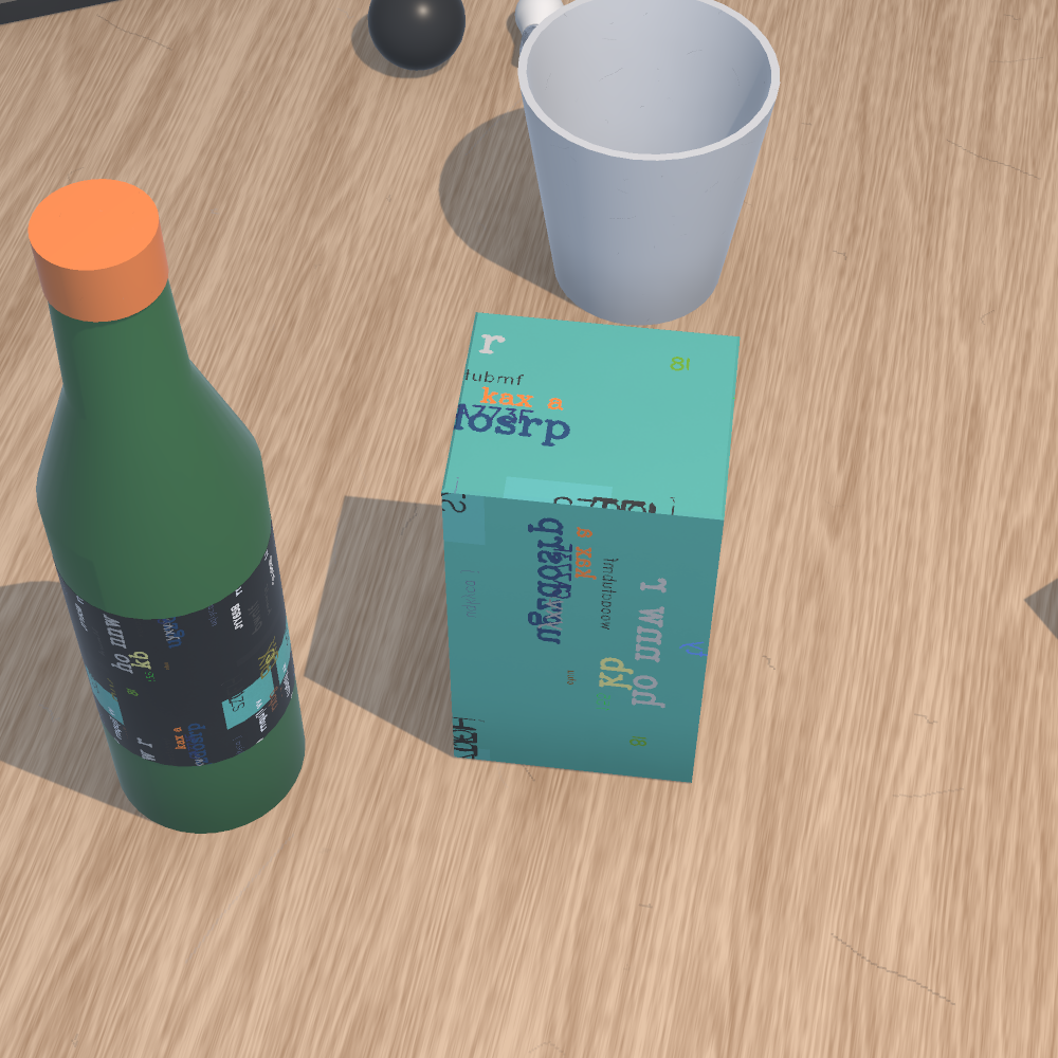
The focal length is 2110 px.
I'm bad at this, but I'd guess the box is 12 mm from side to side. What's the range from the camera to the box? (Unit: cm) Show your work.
Real span ≈ 7.5 cm
Edge pixels: (443, 534), (718, 559)
Span in pixels = √((718 − 443)² + (559 − 534)²) = 276 px
Distance from the camera = focal length × real span / span in pixels = 2110 × 7.5 / 276 = 57.3 cm
